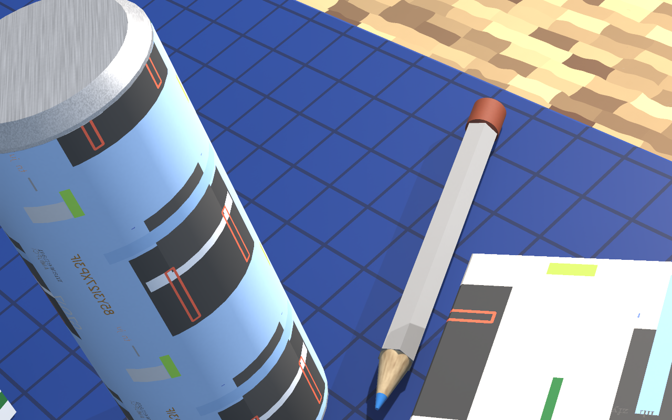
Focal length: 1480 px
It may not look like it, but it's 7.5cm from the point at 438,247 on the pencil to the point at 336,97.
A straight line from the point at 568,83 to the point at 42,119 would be 93.3cm long.
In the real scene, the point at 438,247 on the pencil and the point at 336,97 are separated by 7.5cm, point to point.
